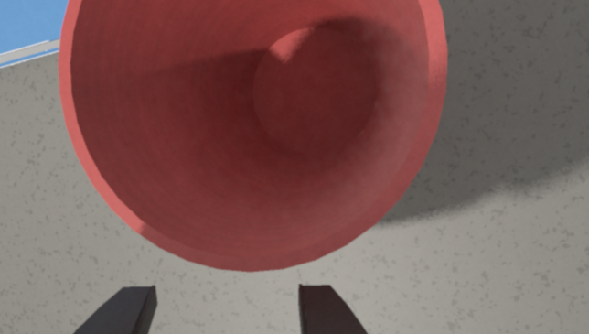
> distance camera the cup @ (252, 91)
It's 19 centimetres away.
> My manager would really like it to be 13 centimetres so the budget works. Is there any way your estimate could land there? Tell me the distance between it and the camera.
Estimated at 19 centimetres.
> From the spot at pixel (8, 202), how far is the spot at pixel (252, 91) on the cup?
About 14 centimetres apart.
